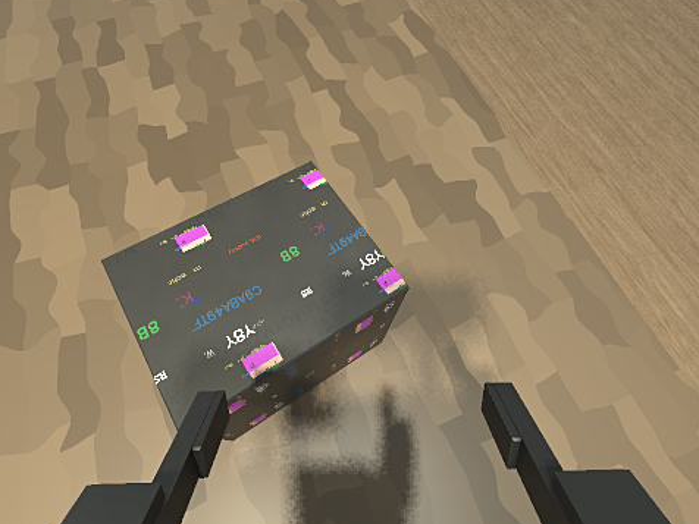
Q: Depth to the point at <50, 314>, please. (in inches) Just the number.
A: 10.4
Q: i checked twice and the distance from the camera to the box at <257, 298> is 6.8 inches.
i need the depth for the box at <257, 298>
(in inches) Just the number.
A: 6.8
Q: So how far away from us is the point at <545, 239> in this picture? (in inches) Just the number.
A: 12.3
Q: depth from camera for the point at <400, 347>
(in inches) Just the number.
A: 10.5
